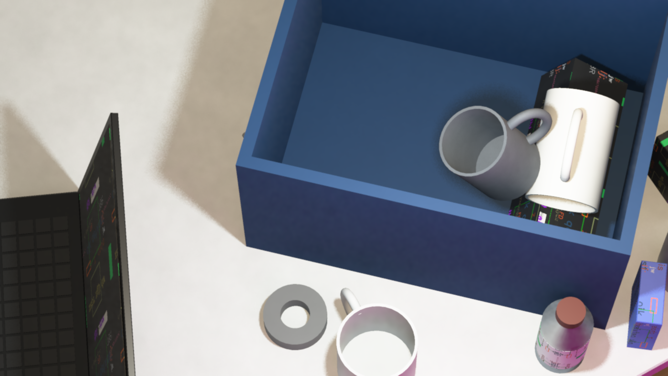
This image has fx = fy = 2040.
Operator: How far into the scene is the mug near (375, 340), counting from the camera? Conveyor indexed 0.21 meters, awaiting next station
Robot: ~2.18 meters
